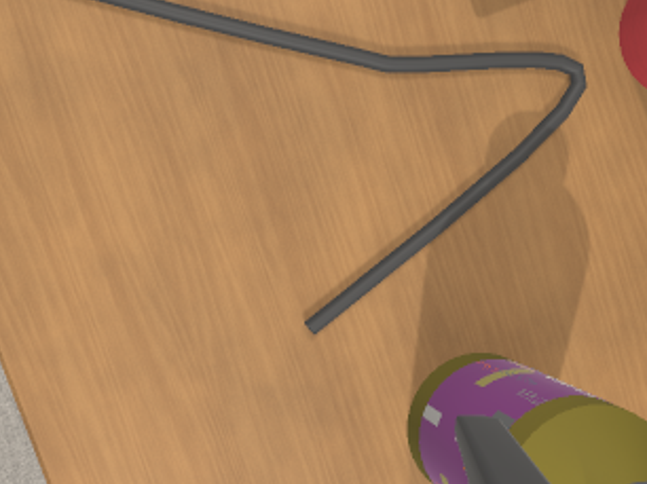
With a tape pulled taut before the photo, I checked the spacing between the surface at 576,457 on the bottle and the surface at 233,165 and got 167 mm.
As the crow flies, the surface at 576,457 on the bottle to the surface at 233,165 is 167 mm.
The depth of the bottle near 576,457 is 297 mm.
